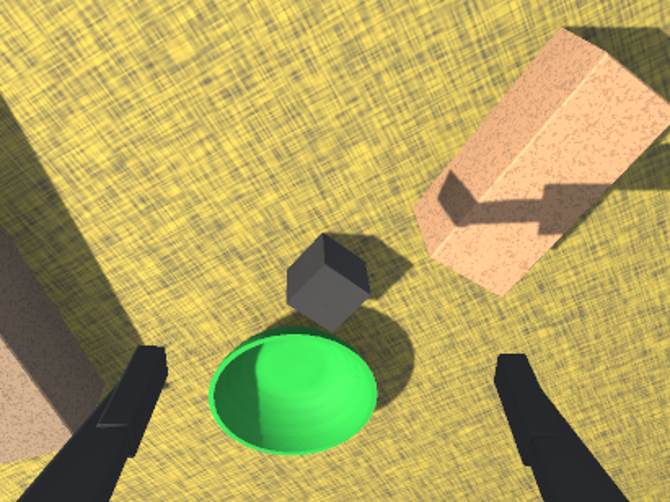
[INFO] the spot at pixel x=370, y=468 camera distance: 41.9 cm
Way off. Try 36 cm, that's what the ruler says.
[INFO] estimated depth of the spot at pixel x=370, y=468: 36 cm
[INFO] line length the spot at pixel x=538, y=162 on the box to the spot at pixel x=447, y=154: 4.9 cm
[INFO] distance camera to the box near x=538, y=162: 21 cm
